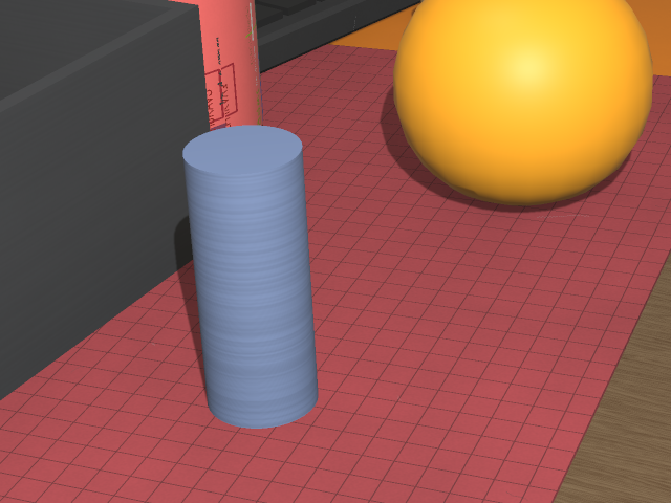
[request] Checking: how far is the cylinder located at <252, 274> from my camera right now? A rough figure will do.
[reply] 0.41 meters
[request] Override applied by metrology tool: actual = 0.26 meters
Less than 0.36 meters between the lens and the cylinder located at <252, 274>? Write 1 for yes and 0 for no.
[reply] 1
